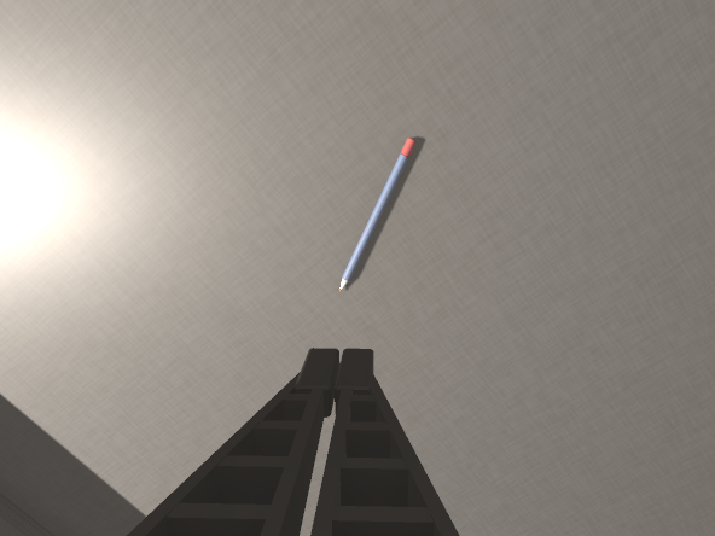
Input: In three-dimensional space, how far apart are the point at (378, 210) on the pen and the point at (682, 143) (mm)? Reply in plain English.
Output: In the real scene, the point at (378, 210) on the pen and the point at (682, 143) are separated by 248 millimeters, point to point.
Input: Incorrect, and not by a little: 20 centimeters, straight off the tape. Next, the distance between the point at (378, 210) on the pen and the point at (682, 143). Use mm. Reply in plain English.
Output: Taking depth into account, the point at (378, 210) on the pen and the point at (682, 143) are 200 millimeters apart.
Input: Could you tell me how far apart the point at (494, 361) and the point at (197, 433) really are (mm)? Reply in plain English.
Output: In the real scene, the point at (494, 361) and the point at (197, 433) are separated by 246 millimeters, point to point.
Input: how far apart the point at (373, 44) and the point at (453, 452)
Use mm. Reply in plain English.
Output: A string stretched from the point at (373, 44) to the point at (453, 452) would measure 307 millimeters.
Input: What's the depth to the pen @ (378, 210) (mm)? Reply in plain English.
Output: The pen @ (378, 210) is at a depth of 267 millimeters.
